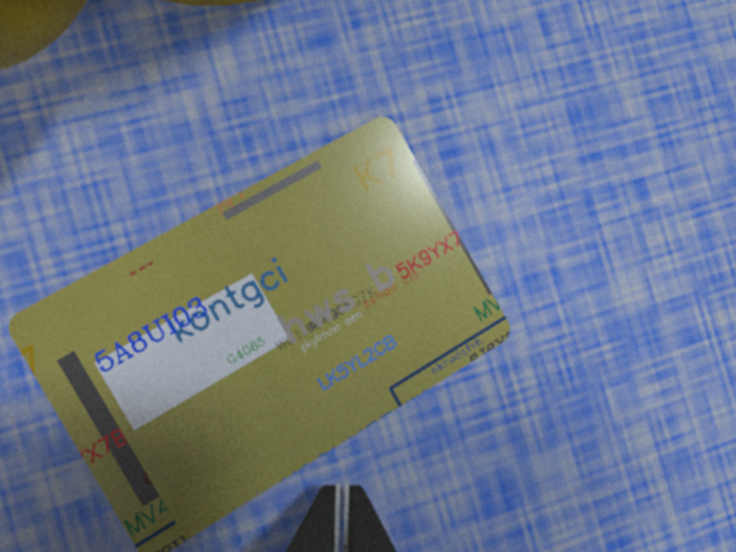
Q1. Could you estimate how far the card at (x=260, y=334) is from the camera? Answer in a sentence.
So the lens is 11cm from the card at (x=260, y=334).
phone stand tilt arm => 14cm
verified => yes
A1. You said it's 11cm.

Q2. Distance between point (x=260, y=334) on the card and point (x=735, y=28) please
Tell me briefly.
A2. Straight line: 11.6cm.

